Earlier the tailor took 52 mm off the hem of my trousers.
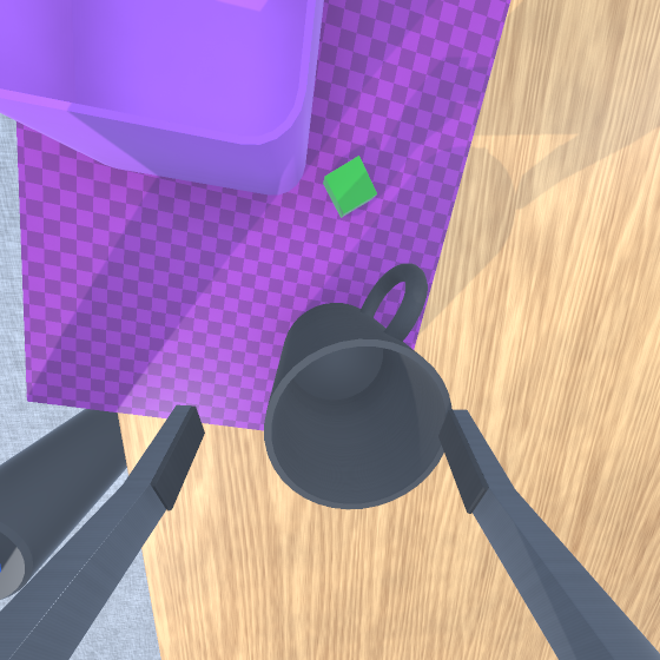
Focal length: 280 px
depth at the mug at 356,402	211 mm
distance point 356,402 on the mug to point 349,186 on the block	150 mm
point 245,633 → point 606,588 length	396 mm
